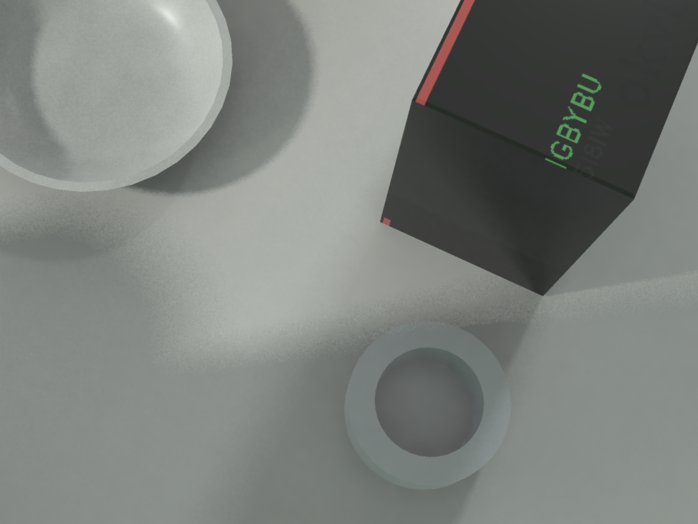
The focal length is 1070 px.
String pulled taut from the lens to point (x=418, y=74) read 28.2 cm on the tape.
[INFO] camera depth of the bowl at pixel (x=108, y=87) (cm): 27.3
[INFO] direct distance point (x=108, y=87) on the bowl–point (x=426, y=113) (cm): 10.6
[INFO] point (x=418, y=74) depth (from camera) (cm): 28.2
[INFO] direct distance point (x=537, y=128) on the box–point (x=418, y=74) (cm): 8.9
